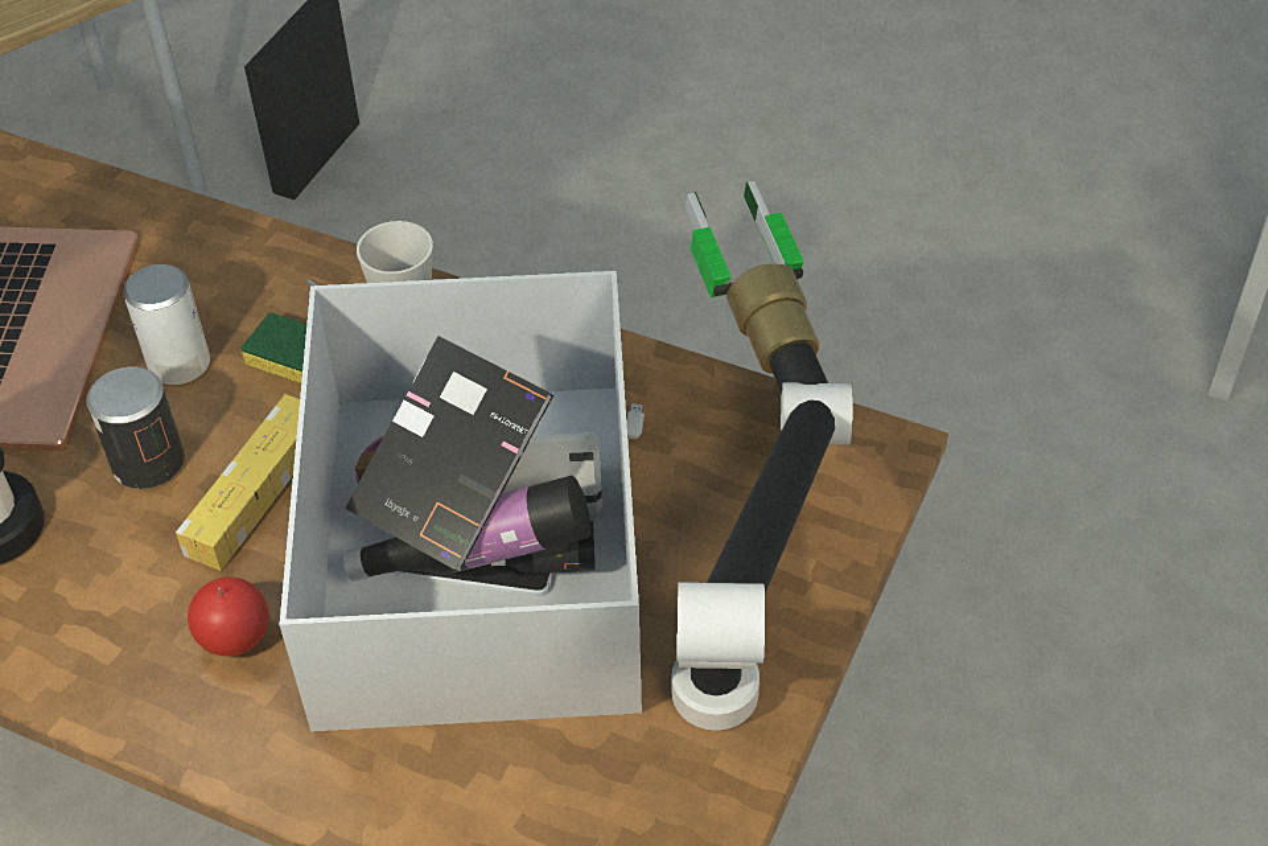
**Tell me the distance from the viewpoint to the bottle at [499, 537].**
162 centimetres.

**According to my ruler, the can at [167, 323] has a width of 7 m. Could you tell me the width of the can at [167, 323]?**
That 7 m doesn't fit this picture. I'd estimate 7 centimetres.

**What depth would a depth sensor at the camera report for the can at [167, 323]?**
181 centimetres.

